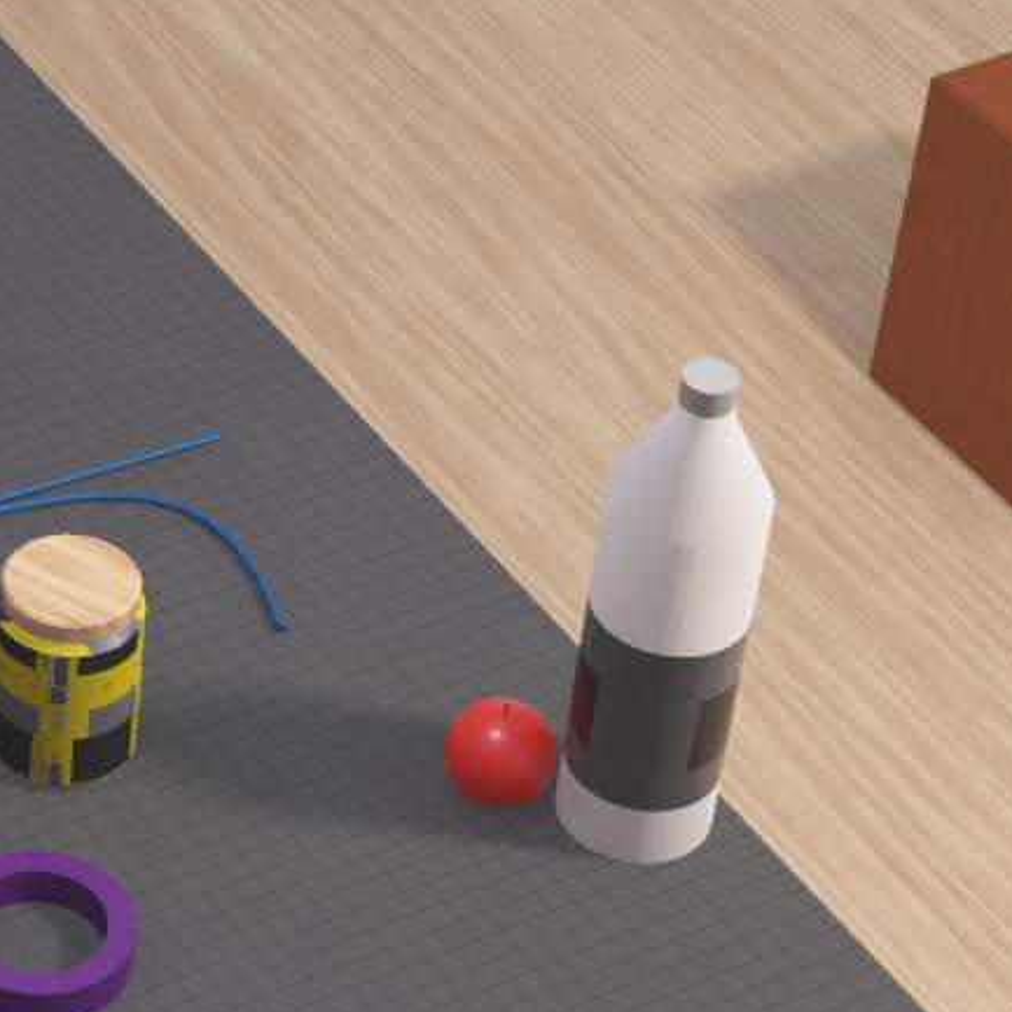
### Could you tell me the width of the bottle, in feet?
0.3 feet

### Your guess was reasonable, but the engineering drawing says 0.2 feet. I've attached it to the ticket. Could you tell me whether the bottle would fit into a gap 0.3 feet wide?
Yes

